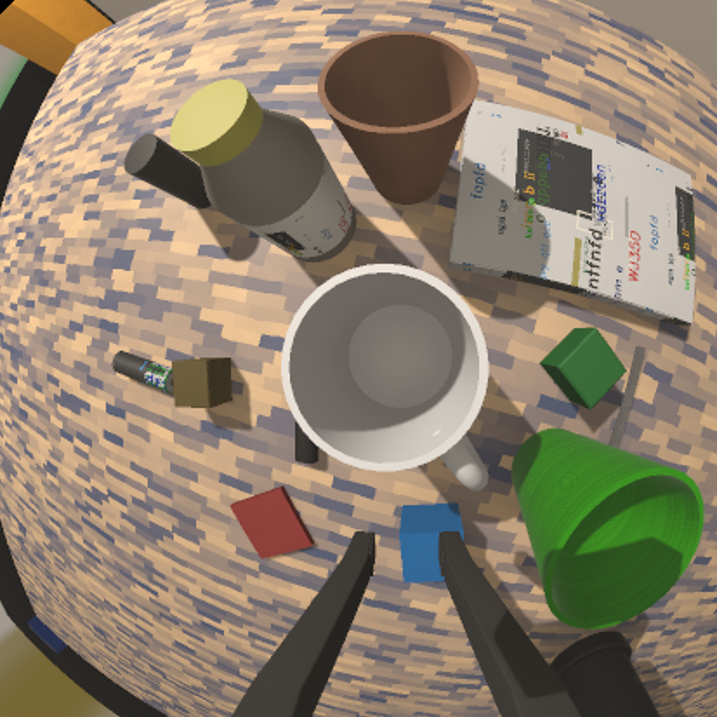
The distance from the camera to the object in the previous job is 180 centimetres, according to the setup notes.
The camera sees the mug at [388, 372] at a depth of 21 centimetres.
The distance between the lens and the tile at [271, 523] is 23 centimetres.
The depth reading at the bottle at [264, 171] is 11 centimetres.
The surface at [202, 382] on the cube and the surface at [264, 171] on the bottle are 14 centimetres apart.
